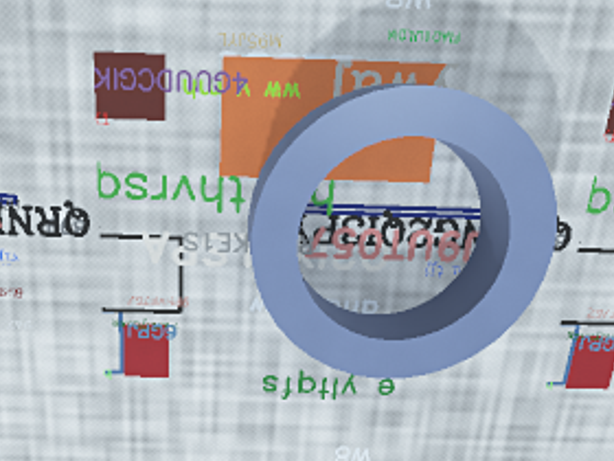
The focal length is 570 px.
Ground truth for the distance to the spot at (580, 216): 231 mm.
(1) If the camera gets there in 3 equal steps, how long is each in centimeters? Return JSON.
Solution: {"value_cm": 7.7}
